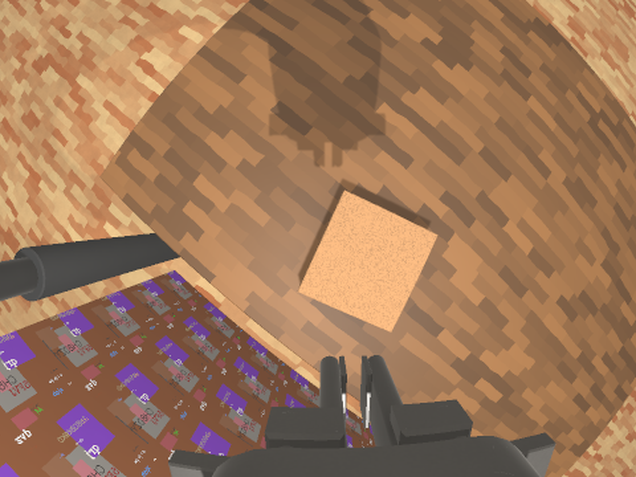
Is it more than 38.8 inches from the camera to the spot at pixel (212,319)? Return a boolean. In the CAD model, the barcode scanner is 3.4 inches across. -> True
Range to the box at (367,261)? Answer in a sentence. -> The depth of the box at (367,261) is 15.8 inches.
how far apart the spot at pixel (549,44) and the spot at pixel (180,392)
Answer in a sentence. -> As the crow flies, the spot at pixel (549,44) to the spot at pixel (180,392) is 39.9 inches.
